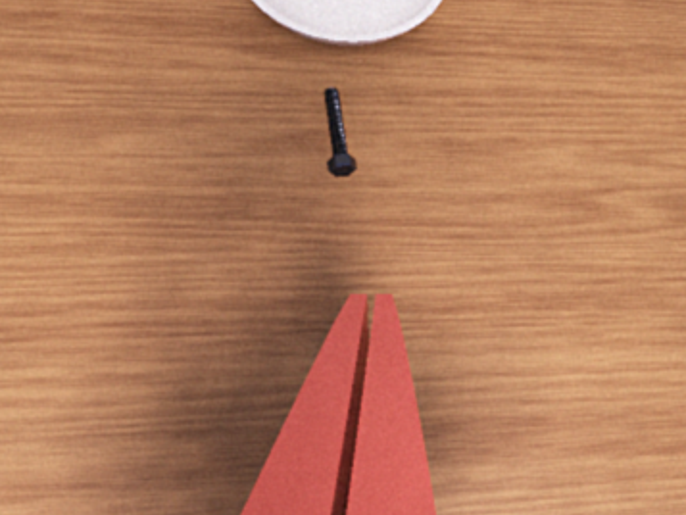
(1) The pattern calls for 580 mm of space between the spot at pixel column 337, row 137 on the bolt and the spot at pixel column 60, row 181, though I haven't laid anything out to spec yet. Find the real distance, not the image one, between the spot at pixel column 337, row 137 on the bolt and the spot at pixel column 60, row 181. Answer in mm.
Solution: roughly 97 mm
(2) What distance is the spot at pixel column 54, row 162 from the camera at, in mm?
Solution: roughly 243 mm
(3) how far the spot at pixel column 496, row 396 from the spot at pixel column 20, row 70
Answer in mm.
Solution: roughly 212 mm
